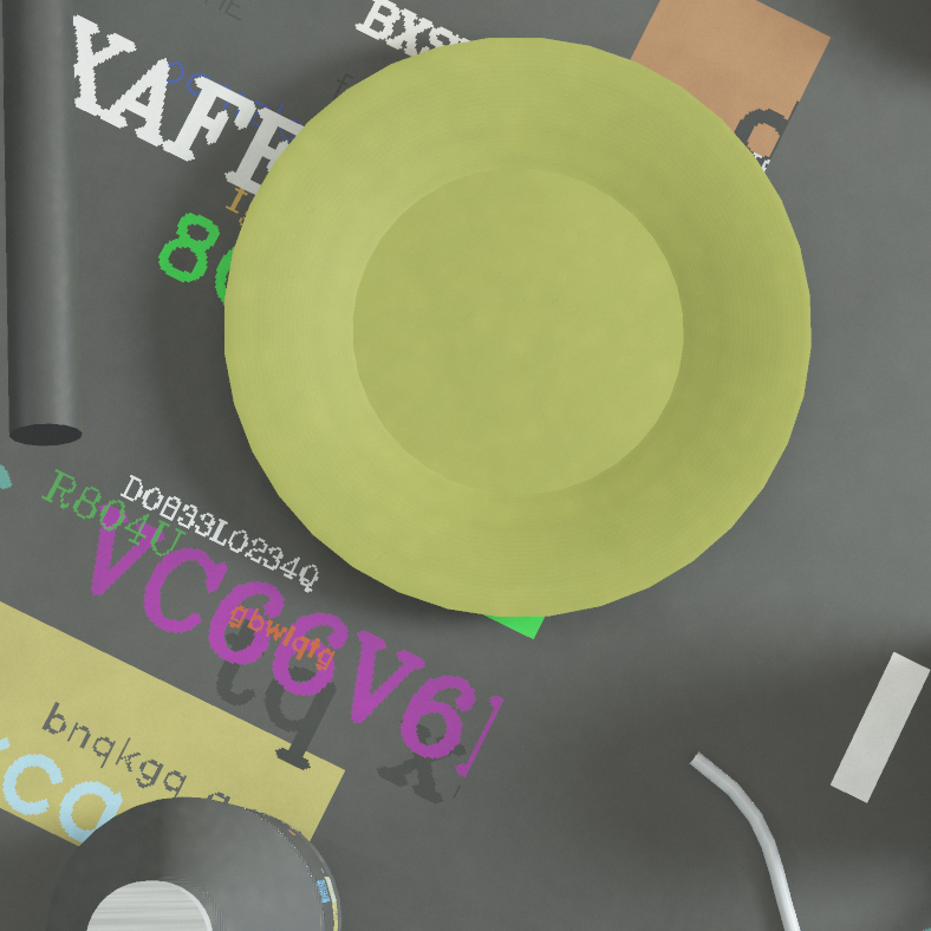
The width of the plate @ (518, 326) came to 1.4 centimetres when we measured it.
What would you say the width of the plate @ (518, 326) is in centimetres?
That 1.4 centimetres doesn't fit this picture. I'd estimate 19.7 centimetres.
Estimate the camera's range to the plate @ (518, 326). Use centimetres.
117.2 centimetres.
